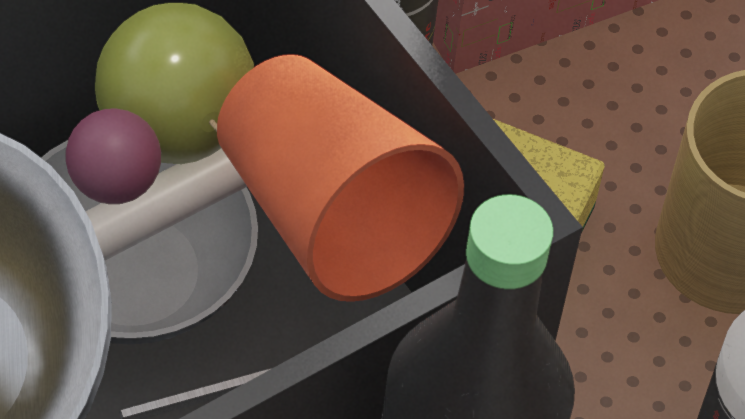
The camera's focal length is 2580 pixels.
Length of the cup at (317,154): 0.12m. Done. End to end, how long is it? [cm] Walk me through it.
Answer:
Real size = 12.0 cm (from the question)
There's nothing to calculate: the length is 12.0 cm.
